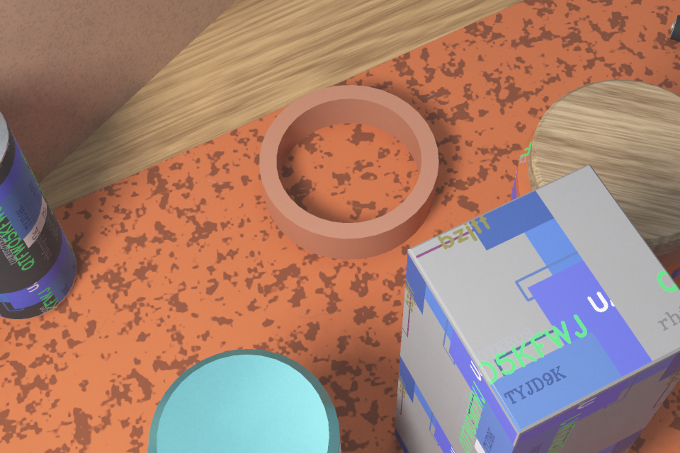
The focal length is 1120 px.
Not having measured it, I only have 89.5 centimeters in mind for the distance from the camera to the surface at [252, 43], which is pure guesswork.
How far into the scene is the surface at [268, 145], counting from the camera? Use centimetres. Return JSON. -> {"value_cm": 58.8}
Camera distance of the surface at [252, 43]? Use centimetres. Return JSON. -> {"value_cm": 64.9}
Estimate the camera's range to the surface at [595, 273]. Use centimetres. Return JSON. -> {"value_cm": 35.5}
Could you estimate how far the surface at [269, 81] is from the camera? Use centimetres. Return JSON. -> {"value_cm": 63.6}
